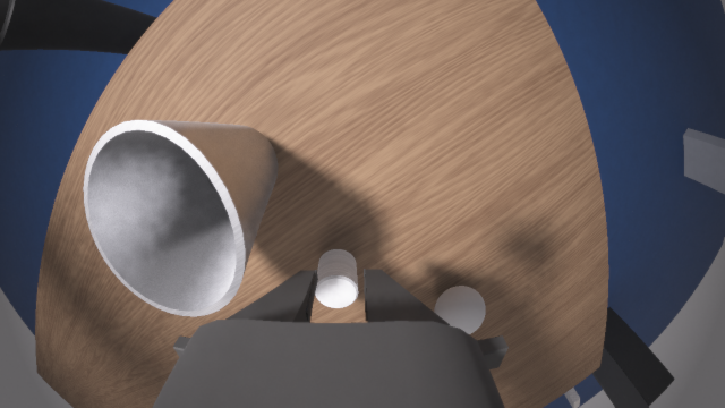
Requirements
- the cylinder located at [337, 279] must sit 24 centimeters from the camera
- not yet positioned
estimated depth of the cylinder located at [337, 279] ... 15.4 centimeters
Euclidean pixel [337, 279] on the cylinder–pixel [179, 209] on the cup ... 9.9 centimeters
